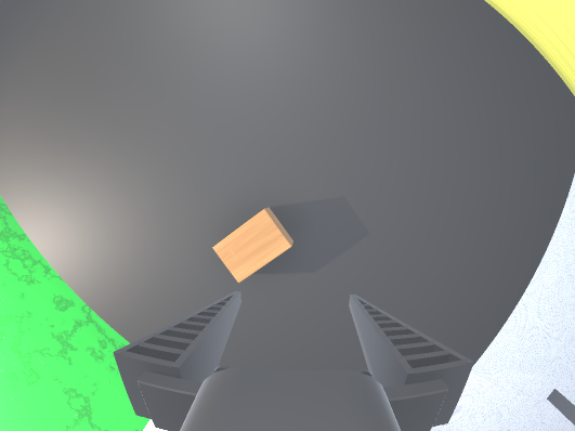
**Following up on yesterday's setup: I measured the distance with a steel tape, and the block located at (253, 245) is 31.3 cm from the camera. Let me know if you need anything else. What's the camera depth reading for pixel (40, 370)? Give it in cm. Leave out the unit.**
40.5

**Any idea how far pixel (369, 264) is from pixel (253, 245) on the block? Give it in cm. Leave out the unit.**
15.8

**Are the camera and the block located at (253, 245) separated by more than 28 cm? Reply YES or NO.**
YES.

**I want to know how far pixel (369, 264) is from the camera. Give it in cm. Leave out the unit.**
34.7

